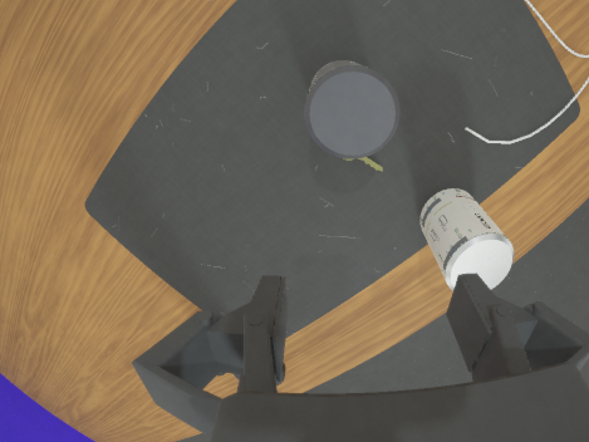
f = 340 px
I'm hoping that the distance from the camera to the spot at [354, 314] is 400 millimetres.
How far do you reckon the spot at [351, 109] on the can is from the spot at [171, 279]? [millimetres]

365 millimetres

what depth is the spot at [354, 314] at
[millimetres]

465 millimetres

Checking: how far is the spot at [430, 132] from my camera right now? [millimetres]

330 millimetres

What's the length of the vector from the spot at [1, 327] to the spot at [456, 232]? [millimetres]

1042 millimetres

